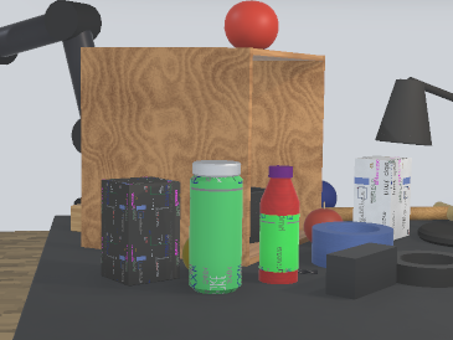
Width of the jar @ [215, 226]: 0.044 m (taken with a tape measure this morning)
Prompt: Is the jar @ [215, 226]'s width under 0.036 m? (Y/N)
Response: N

